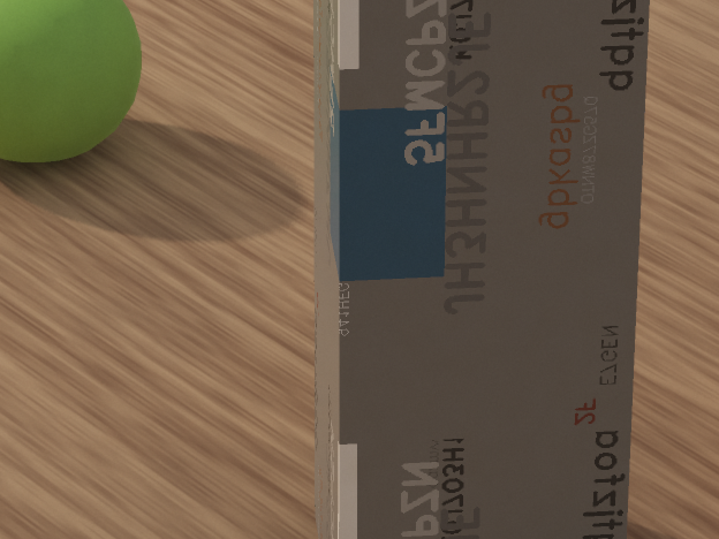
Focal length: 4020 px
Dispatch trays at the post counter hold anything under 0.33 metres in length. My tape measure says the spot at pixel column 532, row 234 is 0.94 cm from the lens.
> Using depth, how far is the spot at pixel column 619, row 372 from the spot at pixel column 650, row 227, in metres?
0.23 metres
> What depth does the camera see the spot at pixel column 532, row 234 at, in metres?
0.94 cm can't be right. It looks like about 0.94 metres.
